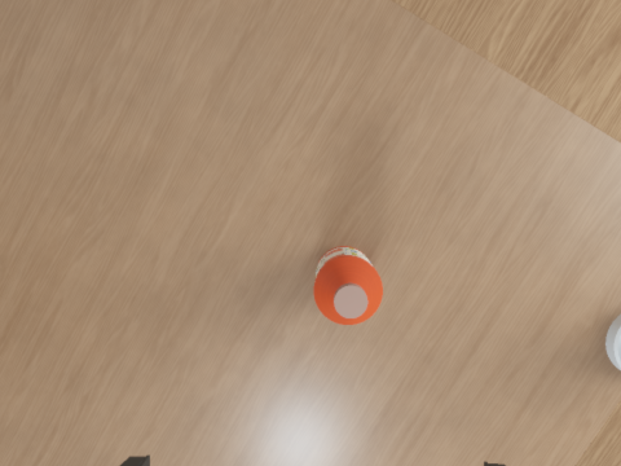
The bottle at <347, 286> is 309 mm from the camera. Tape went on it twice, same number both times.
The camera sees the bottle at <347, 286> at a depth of 309 mm.
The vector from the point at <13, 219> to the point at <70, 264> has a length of 65 mm.
